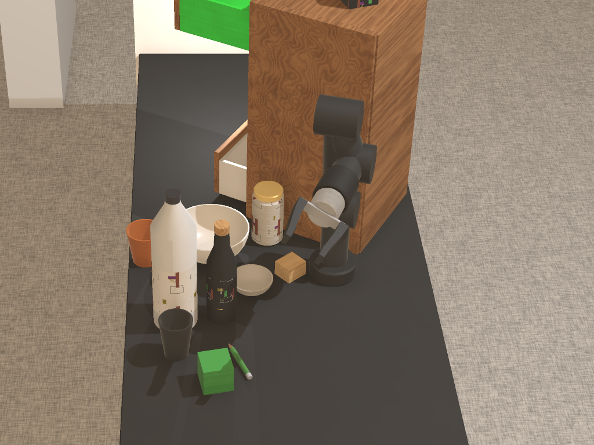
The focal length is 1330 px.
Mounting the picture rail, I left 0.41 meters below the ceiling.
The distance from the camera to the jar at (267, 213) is 2.8 meters.
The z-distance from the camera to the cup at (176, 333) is 2.51 meters.
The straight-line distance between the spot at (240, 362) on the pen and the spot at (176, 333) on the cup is 0.14 meters.
